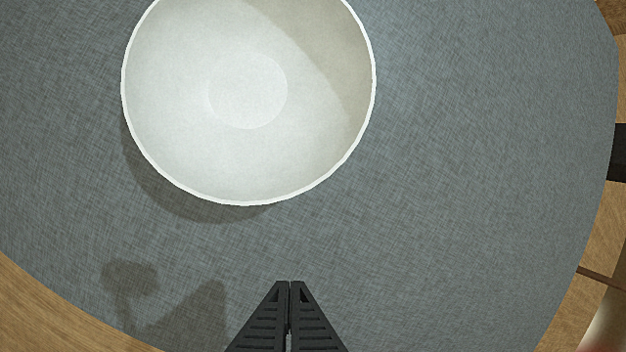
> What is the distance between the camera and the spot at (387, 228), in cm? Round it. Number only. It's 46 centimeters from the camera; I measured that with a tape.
46
